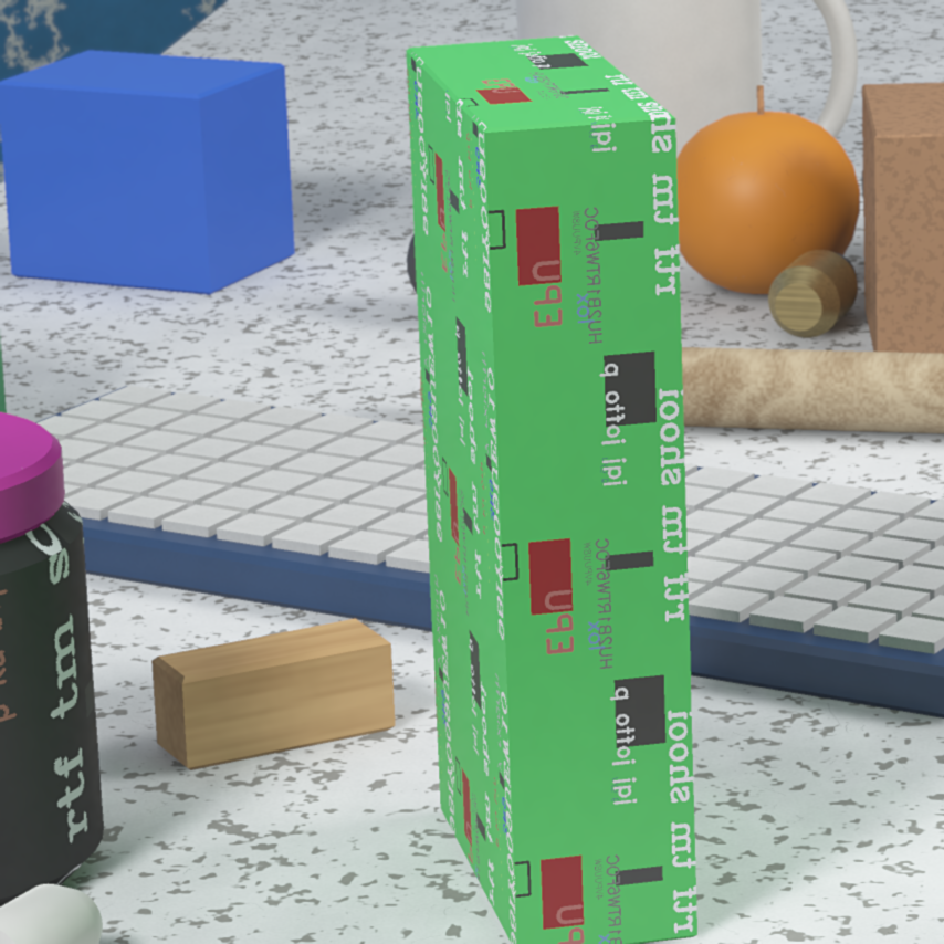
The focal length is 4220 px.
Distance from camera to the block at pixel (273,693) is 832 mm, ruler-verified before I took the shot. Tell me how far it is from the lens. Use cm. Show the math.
Distance from the camera = 83.2 cm, as given
There's nothing to calculate: the depth is 83.2 cm.
